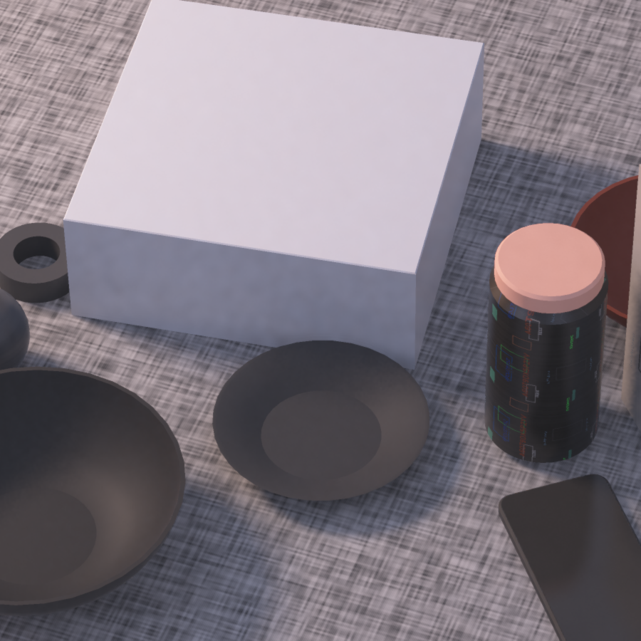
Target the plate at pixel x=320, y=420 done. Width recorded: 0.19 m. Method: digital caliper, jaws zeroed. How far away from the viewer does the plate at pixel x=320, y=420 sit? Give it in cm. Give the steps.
Actual size = 19.0 cm, as given
Edges: (212, 420), (429, 420)
Size in the image = 429 - 212 = 217 px
Focal length ≈ 3430 px
Depth = focal length * actual size / size in the image = 3430 * 19.0 / 217 = 300.3 cm
